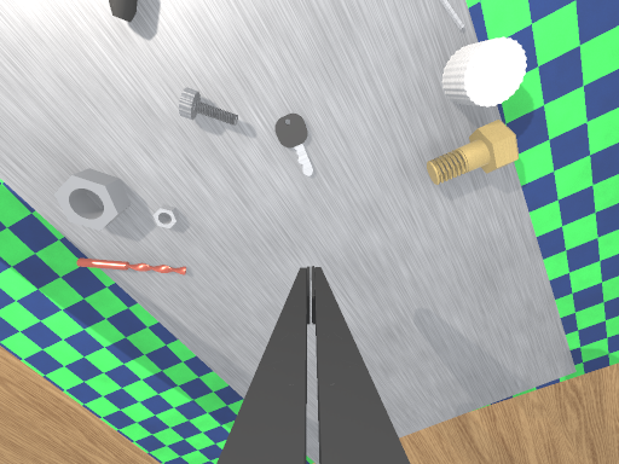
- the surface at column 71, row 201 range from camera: 22.4 centimeters
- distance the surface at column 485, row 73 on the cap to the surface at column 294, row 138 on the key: 12.8 centimeters
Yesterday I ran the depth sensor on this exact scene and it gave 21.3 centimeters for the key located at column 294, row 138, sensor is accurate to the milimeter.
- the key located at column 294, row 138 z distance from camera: 21.3 centimeters
